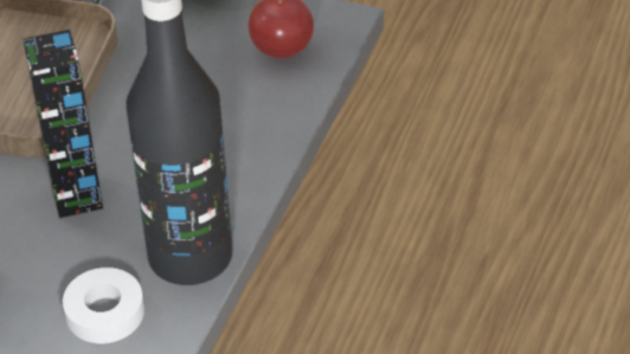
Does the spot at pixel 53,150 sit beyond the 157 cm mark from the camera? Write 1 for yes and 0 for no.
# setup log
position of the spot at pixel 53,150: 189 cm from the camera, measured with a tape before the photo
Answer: 1.
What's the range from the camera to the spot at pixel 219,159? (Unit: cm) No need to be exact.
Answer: 179
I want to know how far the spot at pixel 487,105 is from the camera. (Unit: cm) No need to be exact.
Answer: 341
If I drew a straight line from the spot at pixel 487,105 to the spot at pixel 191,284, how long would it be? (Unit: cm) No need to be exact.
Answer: 162
